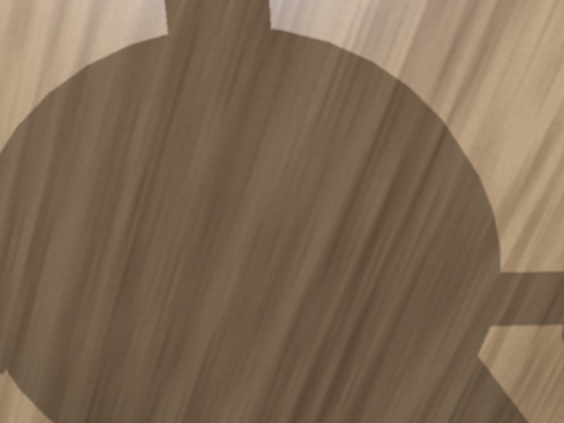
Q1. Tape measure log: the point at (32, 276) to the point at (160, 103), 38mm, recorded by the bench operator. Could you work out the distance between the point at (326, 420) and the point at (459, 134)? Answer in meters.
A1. Approximately 0.059 m.

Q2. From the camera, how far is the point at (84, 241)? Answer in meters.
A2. Approximately 0.164 m.

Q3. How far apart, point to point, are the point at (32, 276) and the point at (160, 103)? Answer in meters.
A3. 0.038 m.

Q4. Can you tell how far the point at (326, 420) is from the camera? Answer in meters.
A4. Approximately 0.183 m.

